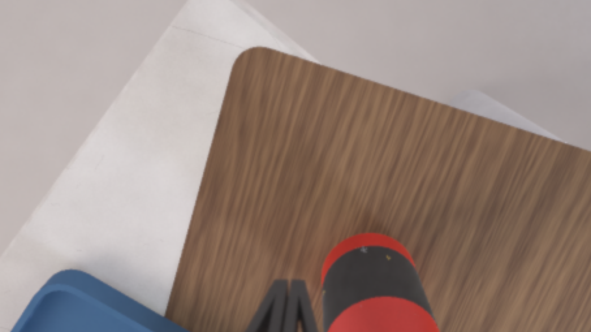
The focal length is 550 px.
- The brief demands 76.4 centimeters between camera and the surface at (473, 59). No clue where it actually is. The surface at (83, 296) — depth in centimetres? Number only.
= 29
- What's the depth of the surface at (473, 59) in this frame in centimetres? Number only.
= 105.3
